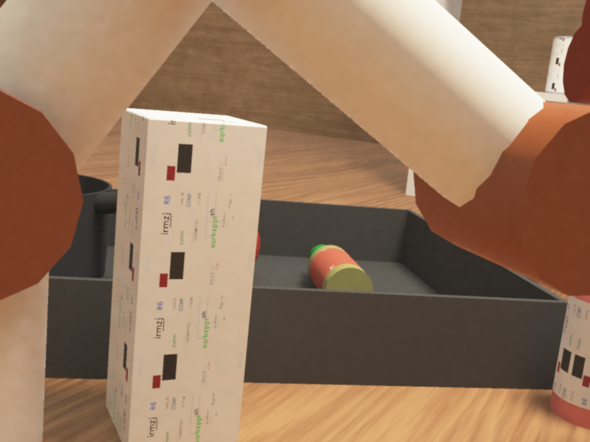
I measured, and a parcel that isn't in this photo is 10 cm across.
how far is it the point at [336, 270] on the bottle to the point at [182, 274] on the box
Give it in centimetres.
Approx. 32.4 cm.
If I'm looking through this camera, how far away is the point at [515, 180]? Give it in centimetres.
Approx. 30.3 cm.
